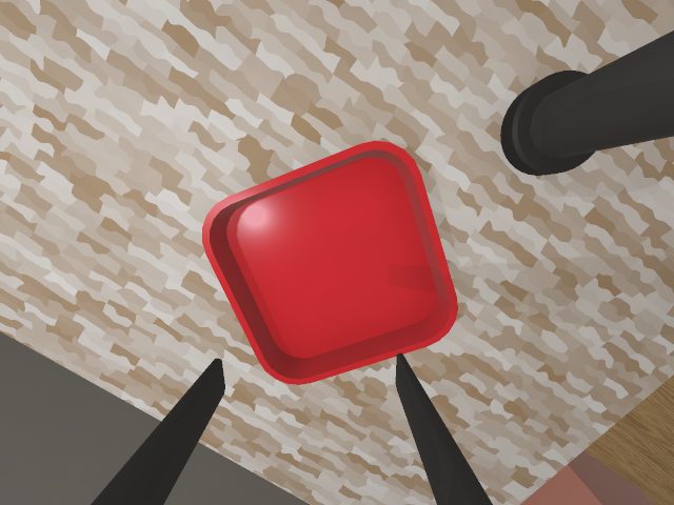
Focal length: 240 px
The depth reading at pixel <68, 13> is 0.23m.
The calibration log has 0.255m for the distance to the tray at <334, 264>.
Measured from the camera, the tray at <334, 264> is 0.255m away.
